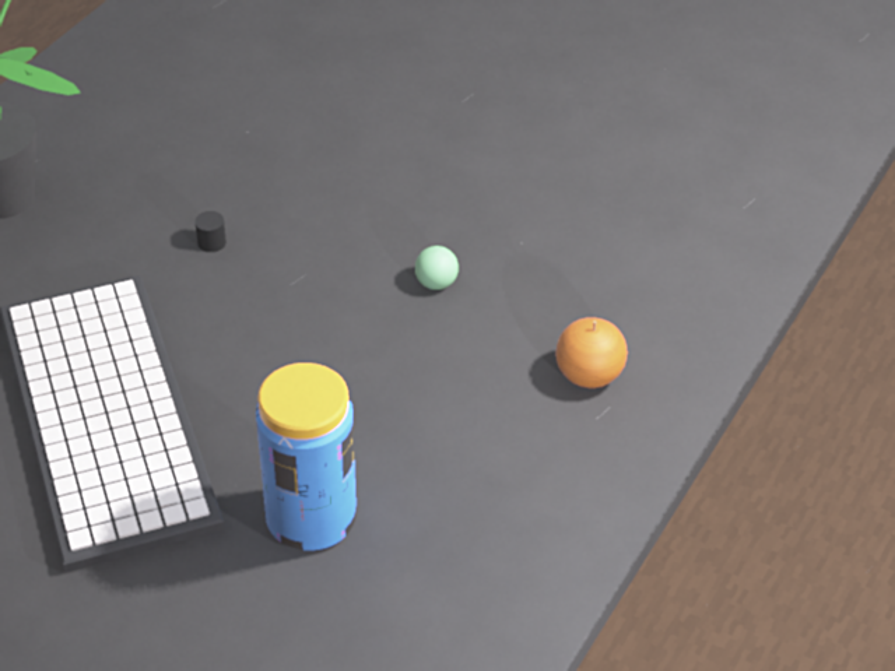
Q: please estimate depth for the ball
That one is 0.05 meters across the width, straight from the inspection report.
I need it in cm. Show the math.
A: Real size = 5.0 cm (as stated)
Endpoints: (416, 267), (457, 267)
Size in pixels = 457 - 416 = 41 px
Focal length ~ 1700 px
Depth = focal length * real size / size in pixels = 1700 * 5.0 / 41 = 207.3 cm
